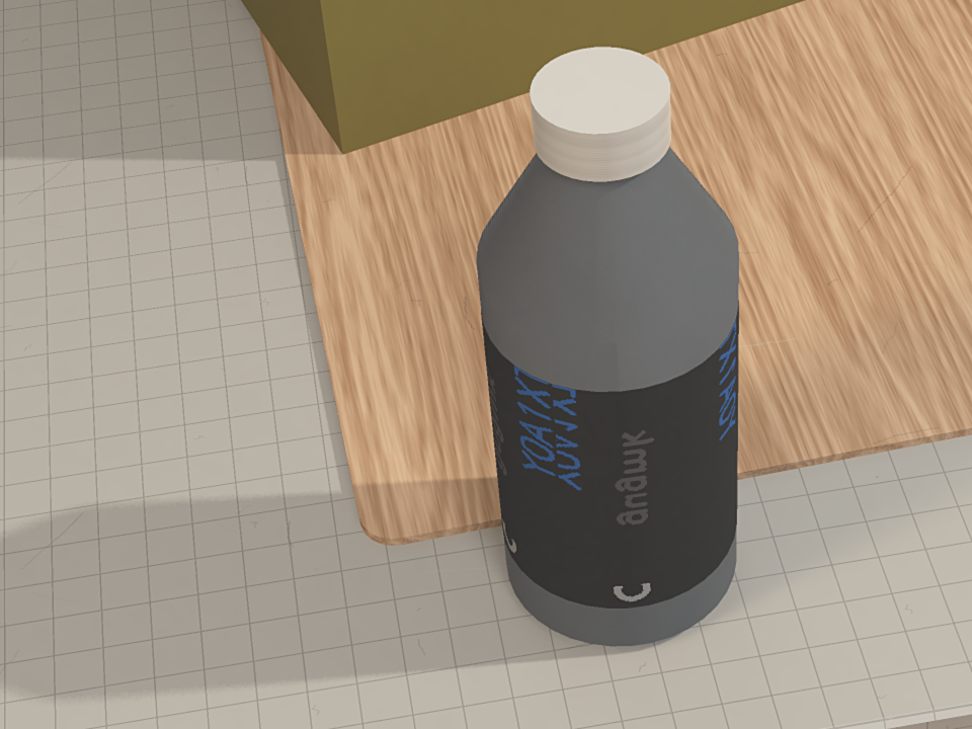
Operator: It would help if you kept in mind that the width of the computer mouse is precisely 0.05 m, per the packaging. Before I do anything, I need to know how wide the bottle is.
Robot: 0.058 m
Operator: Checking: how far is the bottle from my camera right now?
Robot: 0.507 m
